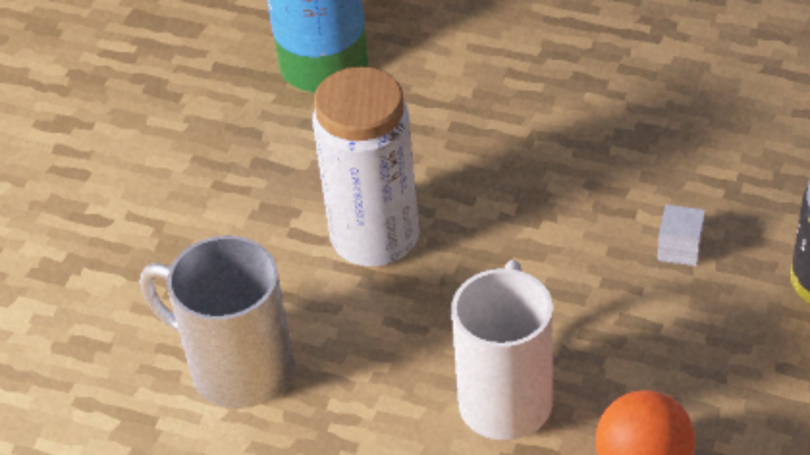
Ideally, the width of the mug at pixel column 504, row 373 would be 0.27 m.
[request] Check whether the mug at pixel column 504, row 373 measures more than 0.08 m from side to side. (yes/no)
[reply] no
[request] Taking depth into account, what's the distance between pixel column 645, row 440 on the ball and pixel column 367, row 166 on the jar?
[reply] around 0.29 m
